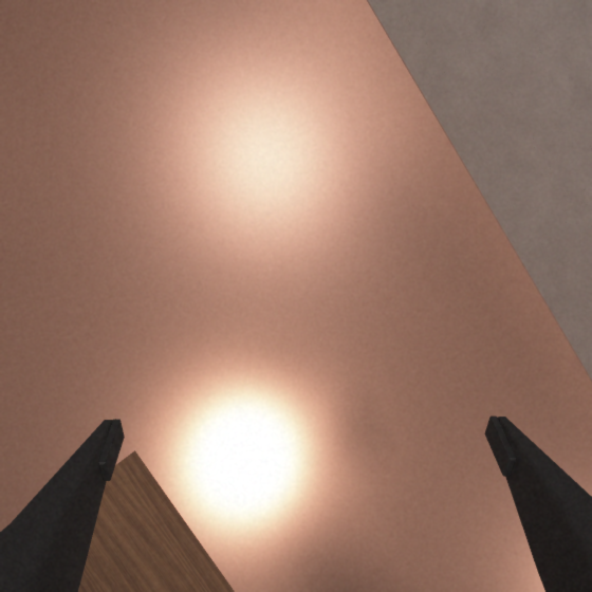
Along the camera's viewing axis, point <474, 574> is 270 millimetres out.
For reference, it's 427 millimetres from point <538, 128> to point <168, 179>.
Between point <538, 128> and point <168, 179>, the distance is 427 millimetres.
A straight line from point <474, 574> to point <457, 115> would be 569 millimetres long.
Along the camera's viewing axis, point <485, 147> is 652 millimetres out.
